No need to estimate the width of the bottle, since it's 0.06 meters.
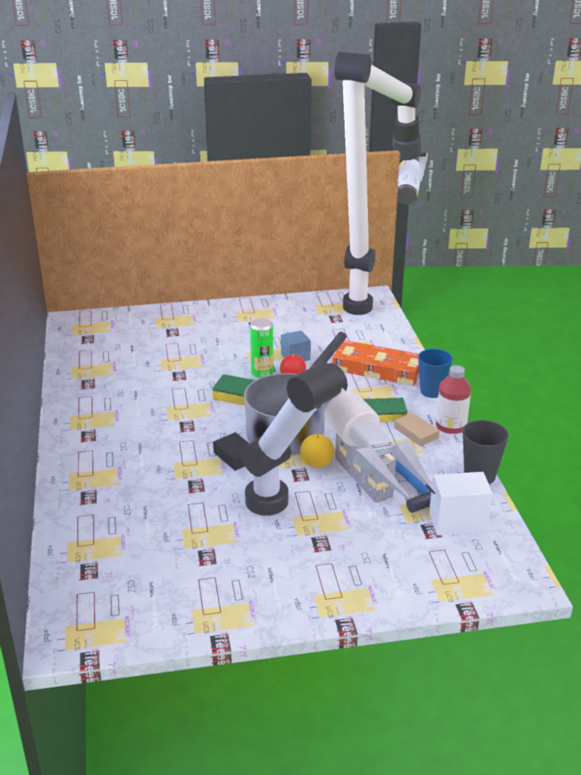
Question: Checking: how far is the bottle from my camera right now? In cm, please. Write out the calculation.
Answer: Real size ≈ 6.0 cm (given)
Opposite edges: (438, 398), (469, 401)
Apparent size = √((469 − 438)² + (401 − 398)²) = 31 px
Focal length ≈ 980 px
Depth = focal length × real size / apparent size = 980 × 6.0 / 31 = 189.7 cm
